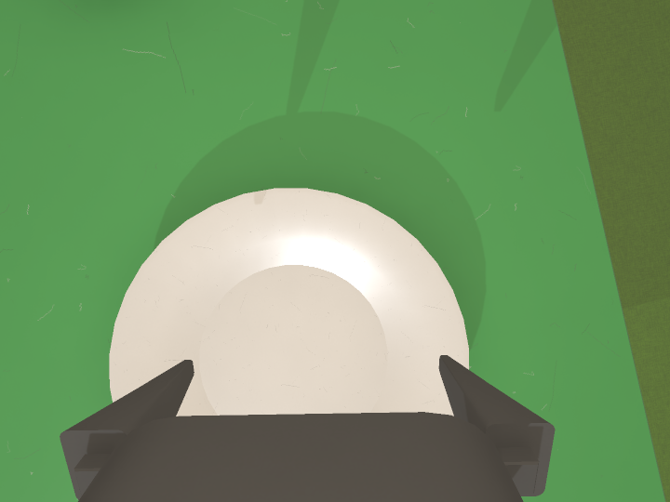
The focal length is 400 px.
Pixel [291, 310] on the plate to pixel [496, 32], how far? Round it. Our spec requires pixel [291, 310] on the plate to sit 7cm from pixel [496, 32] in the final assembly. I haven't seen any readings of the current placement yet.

19cm

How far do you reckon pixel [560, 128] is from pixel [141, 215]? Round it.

23cm

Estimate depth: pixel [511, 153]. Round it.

22cm

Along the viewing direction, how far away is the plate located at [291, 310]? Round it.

21cm

